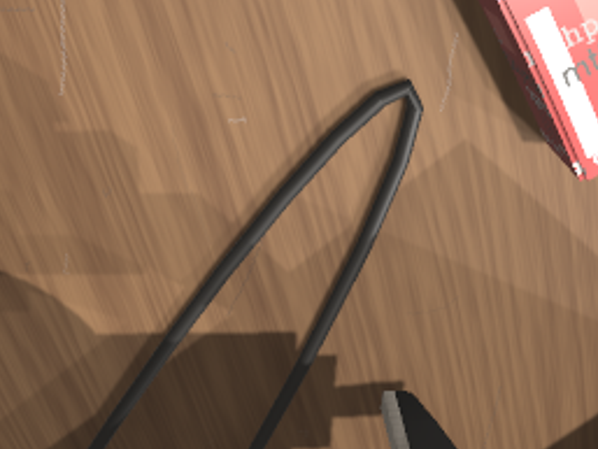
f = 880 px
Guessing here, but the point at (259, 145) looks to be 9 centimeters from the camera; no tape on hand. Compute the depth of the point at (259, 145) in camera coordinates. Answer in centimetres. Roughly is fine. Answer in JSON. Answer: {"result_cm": 15}
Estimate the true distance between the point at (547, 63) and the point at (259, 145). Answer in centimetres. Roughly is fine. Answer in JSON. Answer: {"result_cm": 5}
